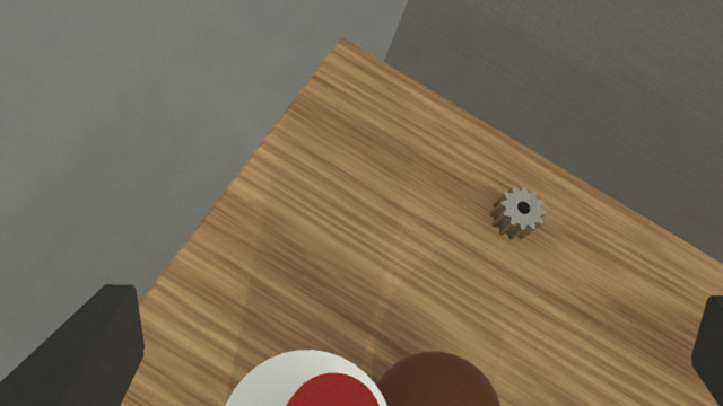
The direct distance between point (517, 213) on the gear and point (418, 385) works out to 159 mm.
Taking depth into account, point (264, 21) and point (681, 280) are 1084 mm apart.
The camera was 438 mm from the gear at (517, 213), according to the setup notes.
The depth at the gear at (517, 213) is 438 mm.
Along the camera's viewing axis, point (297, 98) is 462 mm out.
